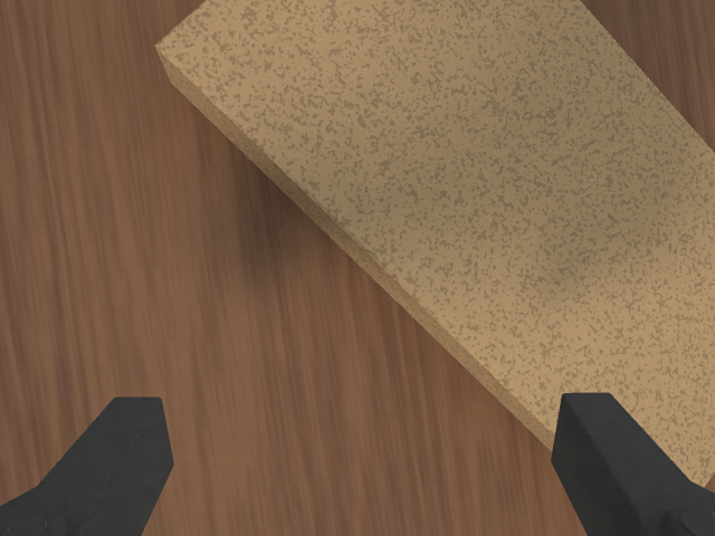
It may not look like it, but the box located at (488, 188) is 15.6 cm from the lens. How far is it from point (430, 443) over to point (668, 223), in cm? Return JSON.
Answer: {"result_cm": 11.1}
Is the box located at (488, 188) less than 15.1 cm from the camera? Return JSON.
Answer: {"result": false}
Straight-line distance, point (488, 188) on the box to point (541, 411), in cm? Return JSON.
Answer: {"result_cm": 7.2}
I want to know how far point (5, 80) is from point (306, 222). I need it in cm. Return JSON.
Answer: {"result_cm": 10.4}
